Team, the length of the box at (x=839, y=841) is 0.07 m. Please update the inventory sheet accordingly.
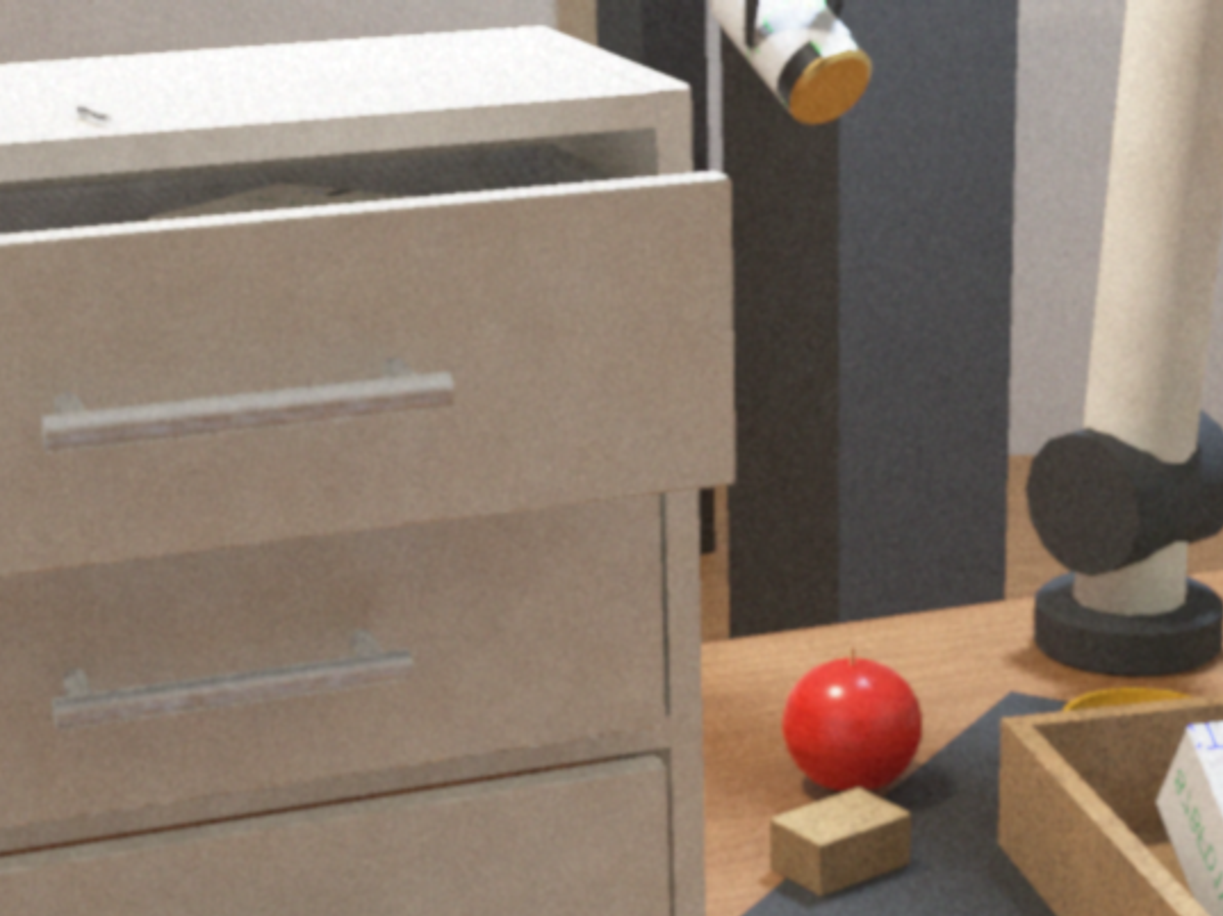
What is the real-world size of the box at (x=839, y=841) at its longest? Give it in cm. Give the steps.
Actual size = 7.0 cm (as stated)
Answer: 7.0 cm
